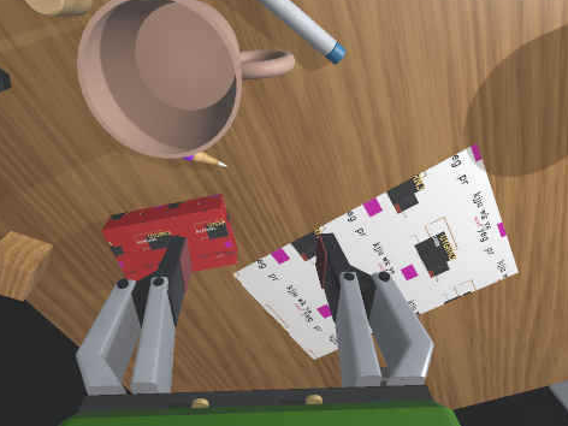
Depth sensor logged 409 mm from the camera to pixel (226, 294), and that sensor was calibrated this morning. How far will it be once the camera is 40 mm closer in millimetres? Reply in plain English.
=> That comes to 369 mm.
